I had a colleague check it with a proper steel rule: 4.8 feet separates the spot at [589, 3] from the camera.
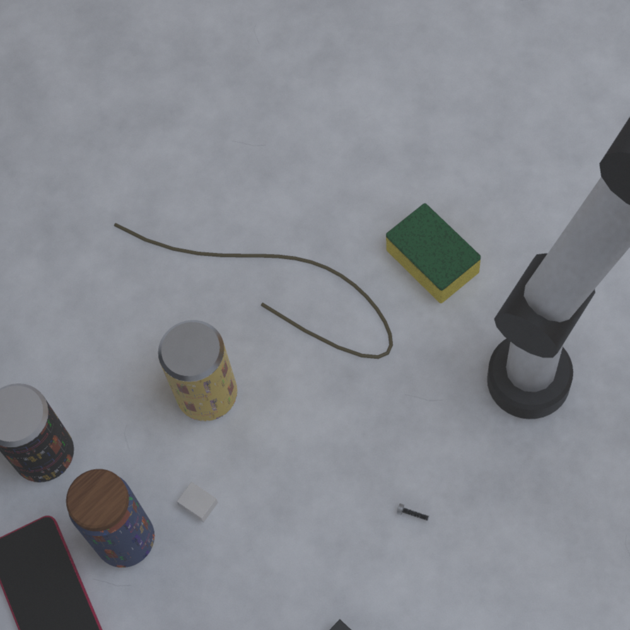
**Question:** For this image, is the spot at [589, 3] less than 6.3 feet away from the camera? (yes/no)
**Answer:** yes

